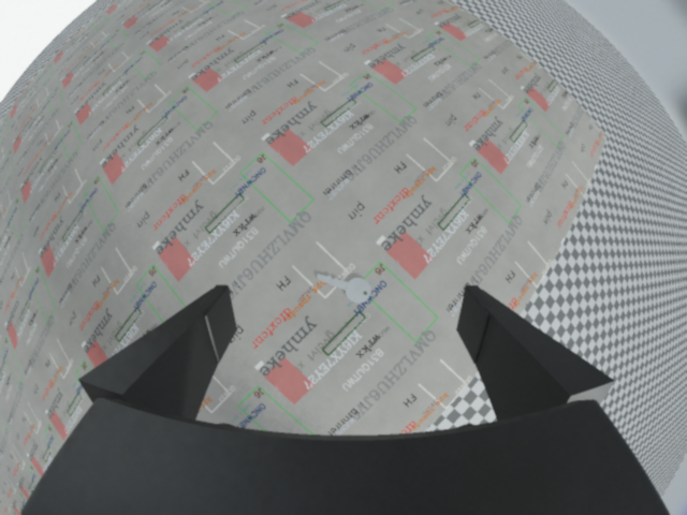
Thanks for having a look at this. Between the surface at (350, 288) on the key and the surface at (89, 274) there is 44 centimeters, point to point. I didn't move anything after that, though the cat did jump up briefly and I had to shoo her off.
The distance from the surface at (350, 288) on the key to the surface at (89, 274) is 44 centimeters.
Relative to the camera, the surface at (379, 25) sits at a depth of 46.5 centimeters.
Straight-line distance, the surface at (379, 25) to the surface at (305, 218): 45 centimeters.
